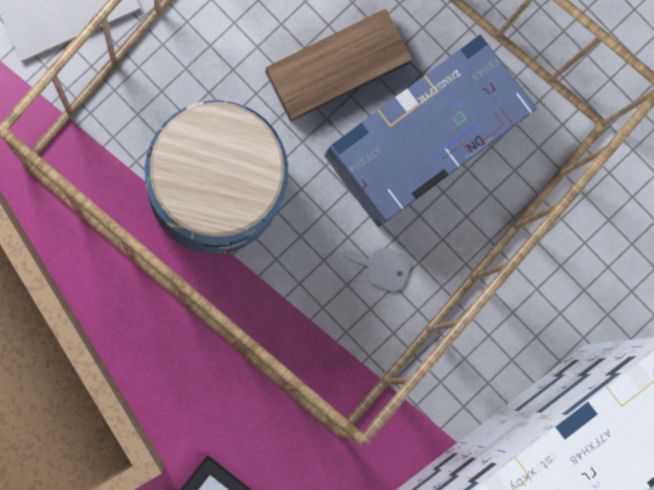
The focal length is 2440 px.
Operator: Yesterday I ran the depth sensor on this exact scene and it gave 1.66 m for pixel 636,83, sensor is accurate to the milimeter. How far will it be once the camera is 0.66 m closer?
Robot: 1 m
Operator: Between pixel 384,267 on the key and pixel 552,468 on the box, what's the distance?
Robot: 0.33 m
